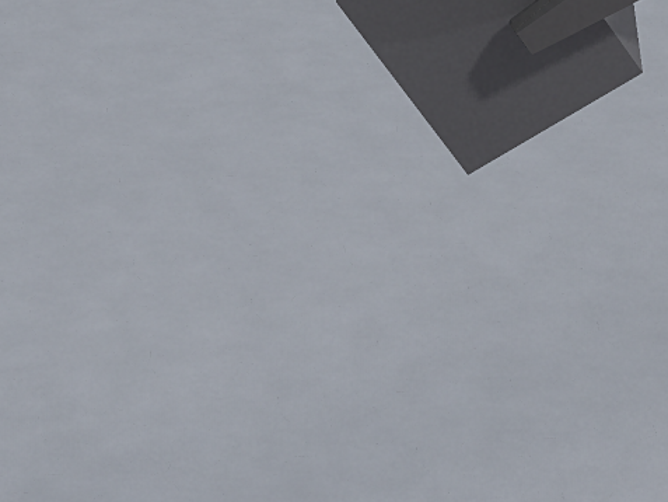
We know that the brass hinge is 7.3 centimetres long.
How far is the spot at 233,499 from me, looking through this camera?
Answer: ~253.3 centimetres
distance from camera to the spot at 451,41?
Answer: ~37.6 centimetres
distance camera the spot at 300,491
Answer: ~254.7 centimetres
